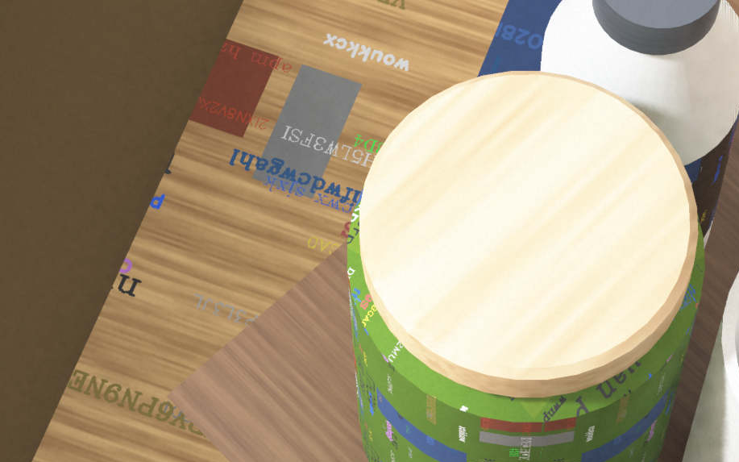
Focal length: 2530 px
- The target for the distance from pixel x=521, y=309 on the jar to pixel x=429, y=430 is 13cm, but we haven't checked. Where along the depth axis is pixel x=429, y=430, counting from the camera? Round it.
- 59cm
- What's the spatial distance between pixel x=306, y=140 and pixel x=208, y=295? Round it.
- 12cm
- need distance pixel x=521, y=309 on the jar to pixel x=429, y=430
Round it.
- 5cm
